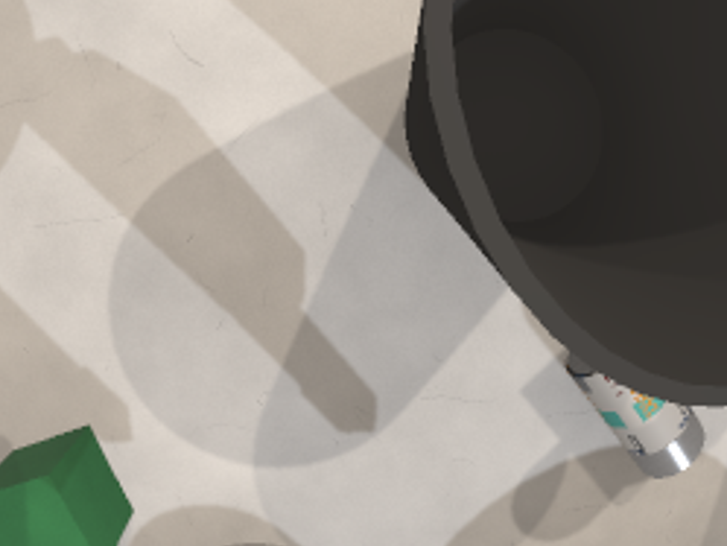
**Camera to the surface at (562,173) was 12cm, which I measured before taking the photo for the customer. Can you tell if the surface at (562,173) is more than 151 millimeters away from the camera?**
no

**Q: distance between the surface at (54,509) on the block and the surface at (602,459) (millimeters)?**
132 millimeters

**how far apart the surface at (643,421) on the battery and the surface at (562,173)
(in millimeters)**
57 millimeters

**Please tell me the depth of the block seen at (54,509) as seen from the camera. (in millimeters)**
100 millimeters

